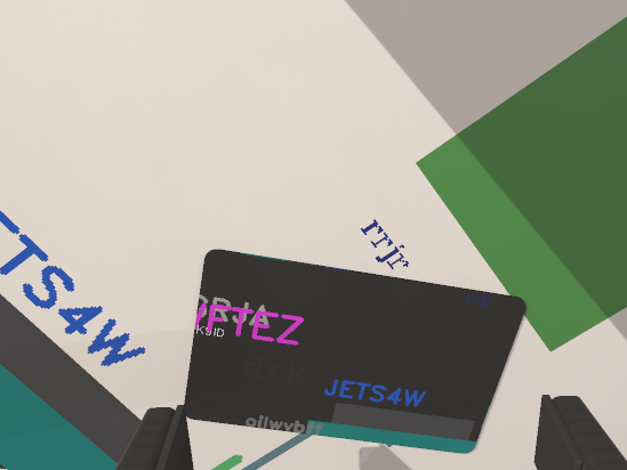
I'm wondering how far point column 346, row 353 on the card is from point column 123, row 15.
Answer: Roughly 101 mm.
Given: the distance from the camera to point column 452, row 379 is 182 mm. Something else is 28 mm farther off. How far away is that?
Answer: 210 mm.
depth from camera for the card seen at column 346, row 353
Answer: Roughly 177 mm.
